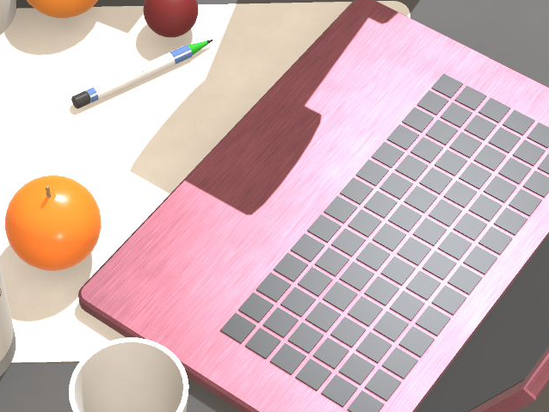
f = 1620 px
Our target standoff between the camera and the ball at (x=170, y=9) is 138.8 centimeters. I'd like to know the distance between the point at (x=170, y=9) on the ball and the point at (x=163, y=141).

9.9 centimeters.

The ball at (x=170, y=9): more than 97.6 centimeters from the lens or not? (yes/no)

Yes.

